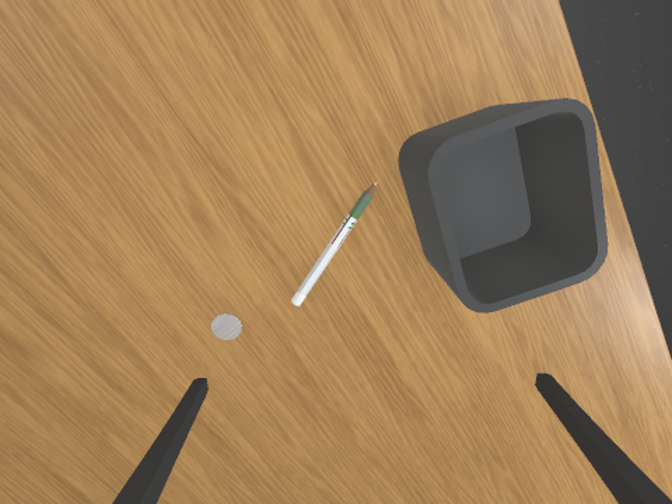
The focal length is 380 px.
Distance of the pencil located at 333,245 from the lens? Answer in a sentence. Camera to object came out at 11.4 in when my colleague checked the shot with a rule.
Along the camera's viewing axis, the pencil located at 333,245 is 11.4 in out.
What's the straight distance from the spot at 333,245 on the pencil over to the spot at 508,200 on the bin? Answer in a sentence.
The 3D distance between the spot at 333,245 on the pencil and the spot at 508,200 on the bin comes to 5.5 in.
